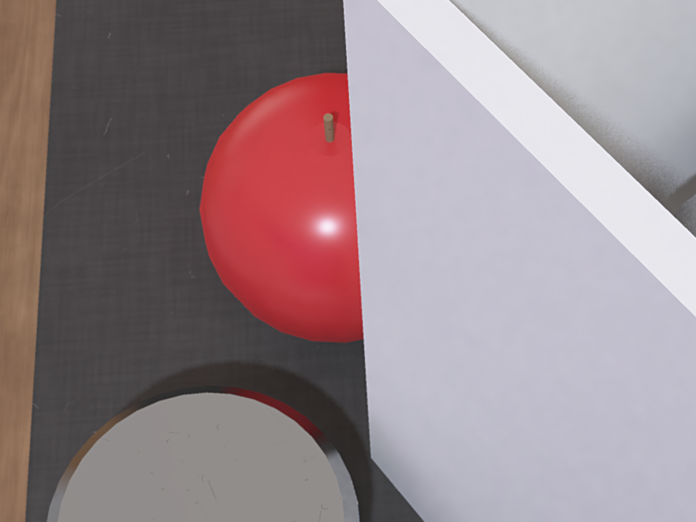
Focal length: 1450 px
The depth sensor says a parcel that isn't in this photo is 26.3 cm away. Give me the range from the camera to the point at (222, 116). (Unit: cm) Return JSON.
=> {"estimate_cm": 49.3}
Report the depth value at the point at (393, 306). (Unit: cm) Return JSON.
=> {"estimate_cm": 32.5}
